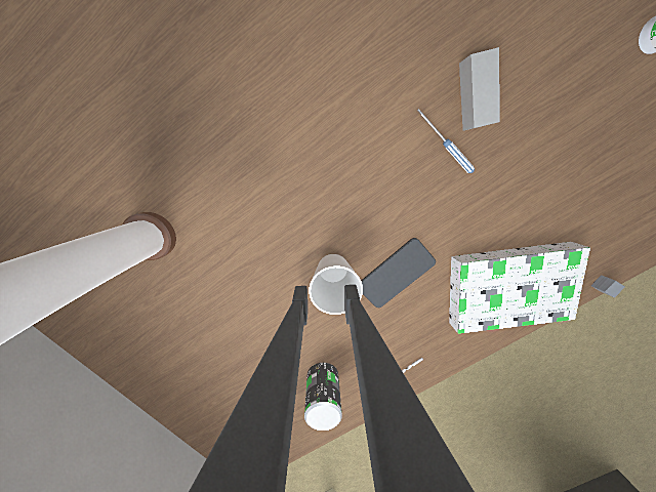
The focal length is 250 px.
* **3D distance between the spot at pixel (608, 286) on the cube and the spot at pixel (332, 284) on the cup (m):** 0.568
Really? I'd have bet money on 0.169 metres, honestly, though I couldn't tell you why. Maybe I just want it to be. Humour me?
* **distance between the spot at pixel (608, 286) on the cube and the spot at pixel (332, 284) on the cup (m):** 0.568
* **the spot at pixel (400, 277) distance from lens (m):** 0.509
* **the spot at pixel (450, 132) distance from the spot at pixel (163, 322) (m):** 0.684
